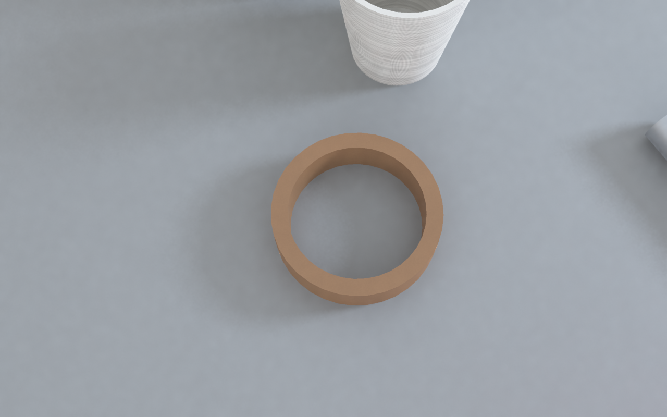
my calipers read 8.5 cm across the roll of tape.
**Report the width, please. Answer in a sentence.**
For the roll of tape, the width is 8.5 cm.

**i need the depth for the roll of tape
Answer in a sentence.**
The z-distance from the camera to the roll of tape is 39.2 cm.

